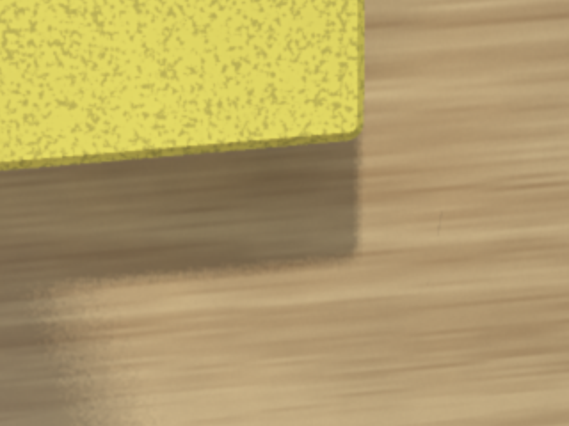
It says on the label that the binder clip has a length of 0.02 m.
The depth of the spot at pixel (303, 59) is 0.12 m.
